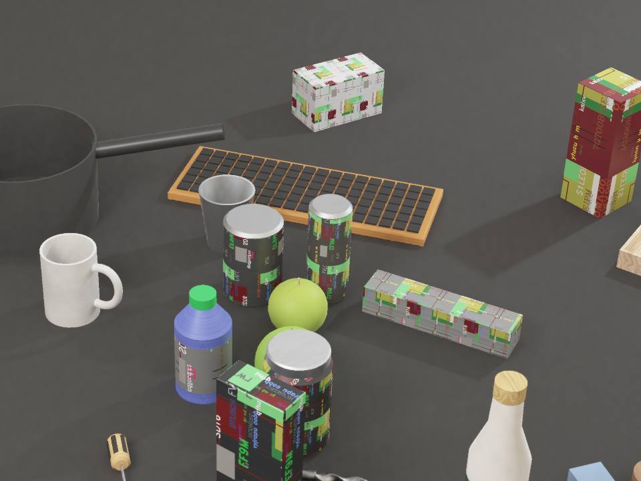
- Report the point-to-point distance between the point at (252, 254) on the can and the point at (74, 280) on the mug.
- Approximately 0.21 meters
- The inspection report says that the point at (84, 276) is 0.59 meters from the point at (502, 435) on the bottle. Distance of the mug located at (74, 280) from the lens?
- Approximately 1.69 meters
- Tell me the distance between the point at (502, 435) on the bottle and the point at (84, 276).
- 0.59 meters
